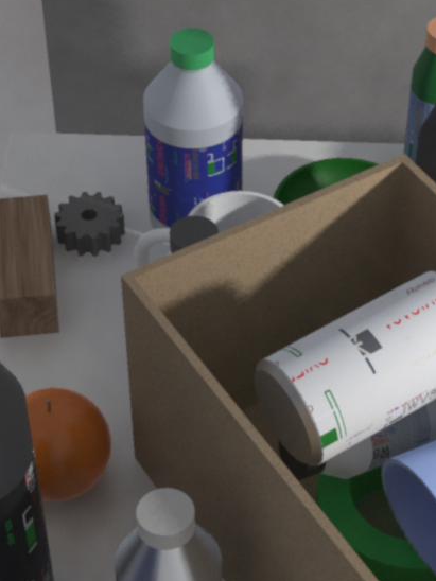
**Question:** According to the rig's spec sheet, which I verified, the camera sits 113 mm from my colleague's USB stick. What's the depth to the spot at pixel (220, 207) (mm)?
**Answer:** 1070

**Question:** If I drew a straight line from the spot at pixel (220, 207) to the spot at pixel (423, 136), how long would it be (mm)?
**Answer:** 153

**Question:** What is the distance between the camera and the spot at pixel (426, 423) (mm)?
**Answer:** 911

